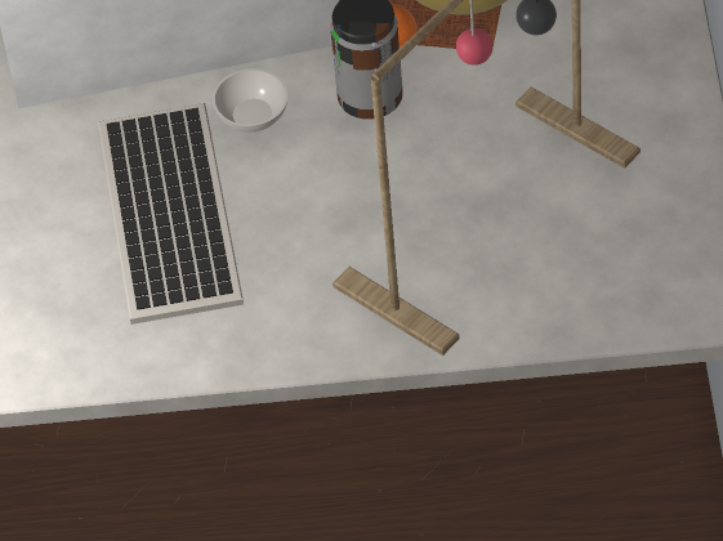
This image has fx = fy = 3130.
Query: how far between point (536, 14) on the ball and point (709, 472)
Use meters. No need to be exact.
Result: ~0.9 meters
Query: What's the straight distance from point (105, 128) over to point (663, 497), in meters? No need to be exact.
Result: Roughly 0.9 meters.
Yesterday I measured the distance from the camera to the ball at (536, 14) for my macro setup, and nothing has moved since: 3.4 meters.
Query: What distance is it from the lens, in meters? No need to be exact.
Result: The camera is 3.4 meters from the ball at (536, 14).
